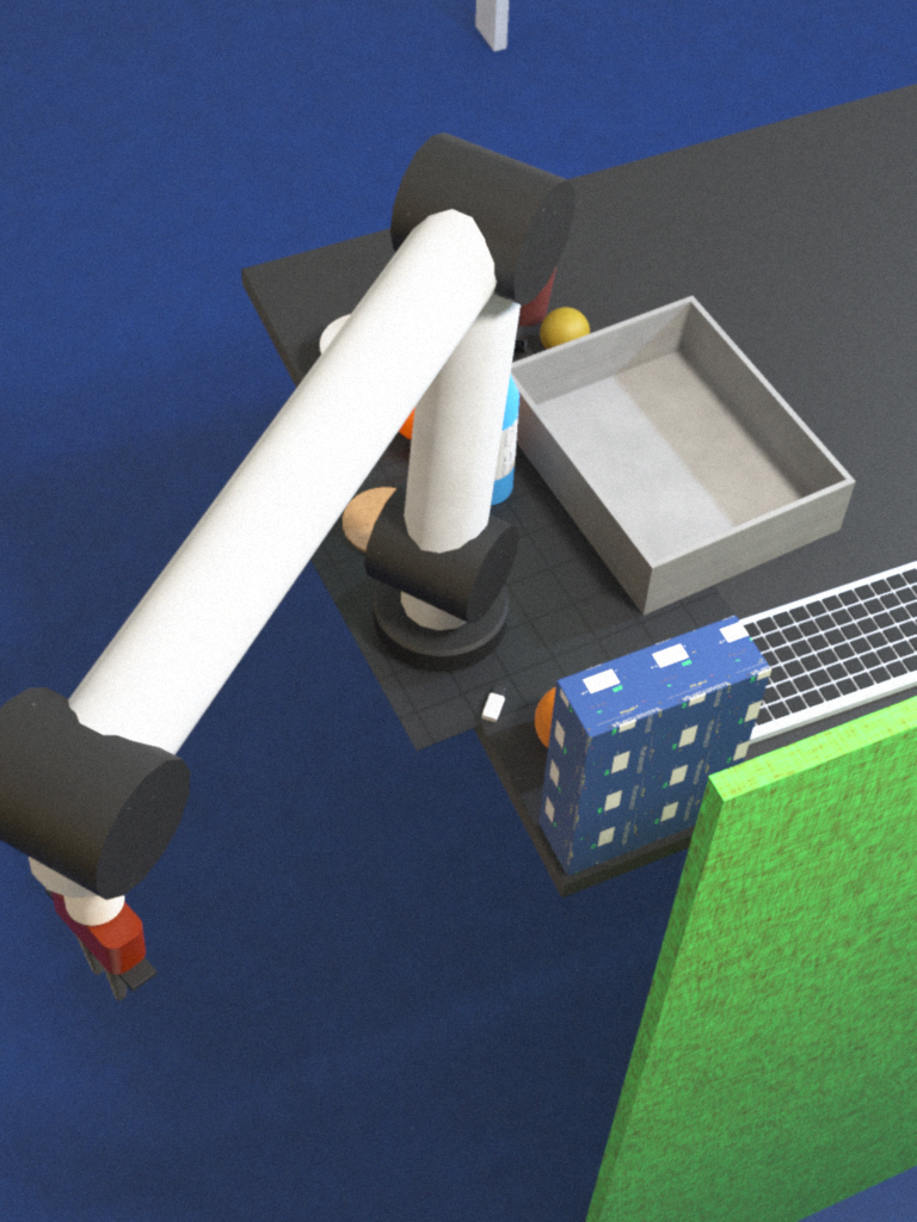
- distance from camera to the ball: 1.9 m
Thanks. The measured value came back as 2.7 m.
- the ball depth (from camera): 2.7 m
